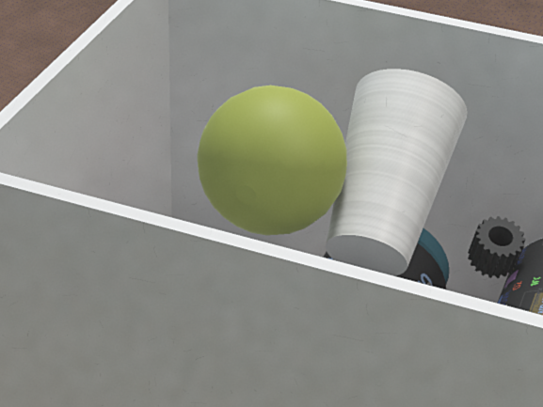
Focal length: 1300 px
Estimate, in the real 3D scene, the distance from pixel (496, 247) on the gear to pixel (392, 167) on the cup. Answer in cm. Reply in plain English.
About 9.7 centimetres.
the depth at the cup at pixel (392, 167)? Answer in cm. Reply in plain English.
Roughly 70.4 centimetres from the viewpoint.
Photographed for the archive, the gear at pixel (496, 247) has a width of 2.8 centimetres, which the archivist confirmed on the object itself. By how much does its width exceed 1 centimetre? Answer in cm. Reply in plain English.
That would be 1.8 centimetres.
